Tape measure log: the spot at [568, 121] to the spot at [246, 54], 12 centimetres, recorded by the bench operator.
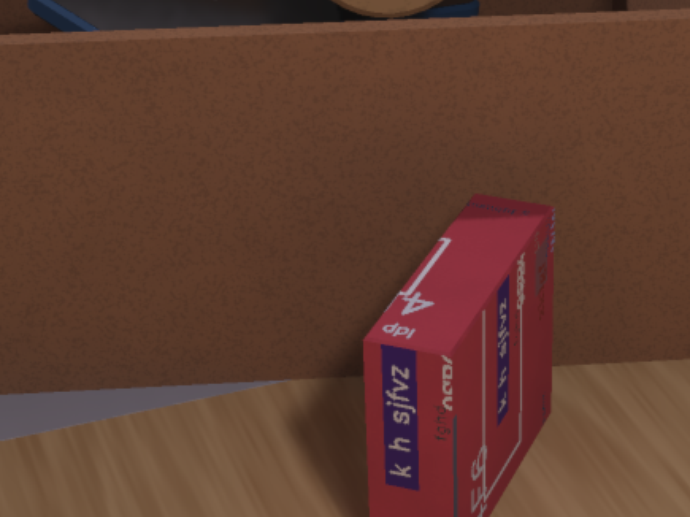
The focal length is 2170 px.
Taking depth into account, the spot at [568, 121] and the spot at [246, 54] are 12 centimetres apart.
